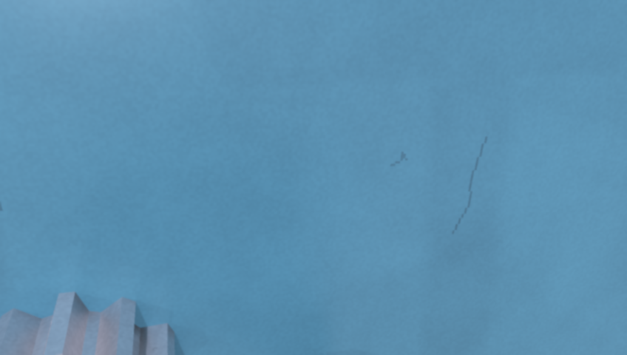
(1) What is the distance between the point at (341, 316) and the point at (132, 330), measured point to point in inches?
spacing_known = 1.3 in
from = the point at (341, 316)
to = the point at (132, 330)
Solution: Straight-line distance, the point at (341, 316) to the point at (132, 330): 1.3 in.
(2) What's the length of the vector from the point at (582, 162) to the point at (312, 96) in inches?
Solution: Going straight from the point at (582, 162) to the point at (312, 96) covers 1.8 in.
